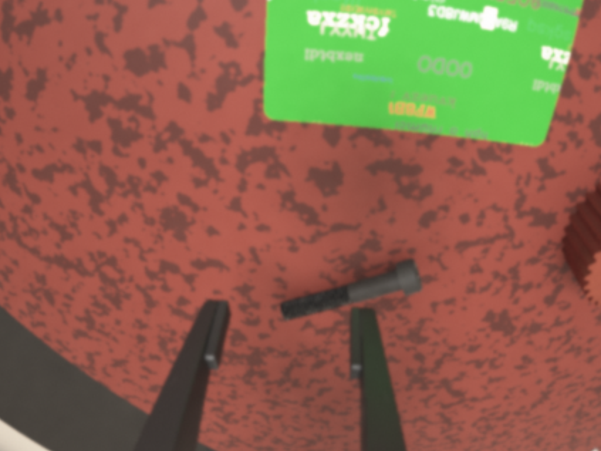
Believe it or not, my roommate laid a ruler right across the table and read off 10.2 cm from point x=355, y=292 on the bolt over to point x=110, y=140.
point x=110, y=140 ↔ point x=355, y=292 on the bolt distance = 10.2 cm
